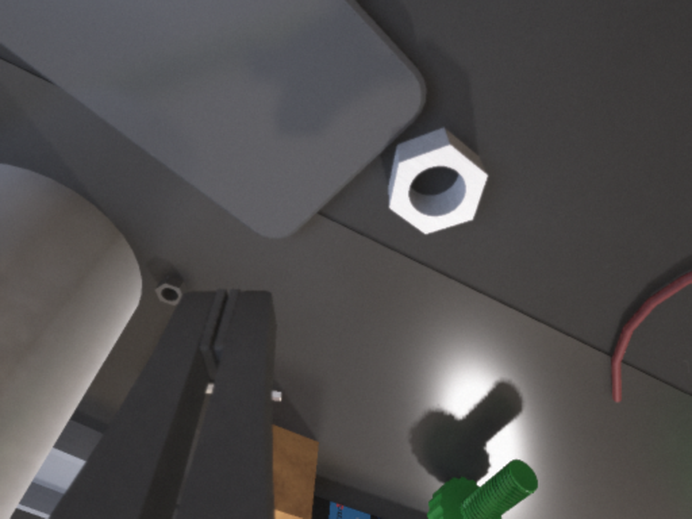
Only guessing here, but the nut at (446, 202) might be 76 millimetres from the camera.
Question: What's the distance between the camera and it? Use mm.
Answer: Approximately 147 millimetres

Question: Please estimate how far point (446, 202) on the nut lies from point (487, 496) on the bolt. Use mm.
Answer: Approximately 156 millimetres

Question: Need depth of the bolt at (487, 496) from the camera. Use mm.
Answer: Approximately 223 millimetres

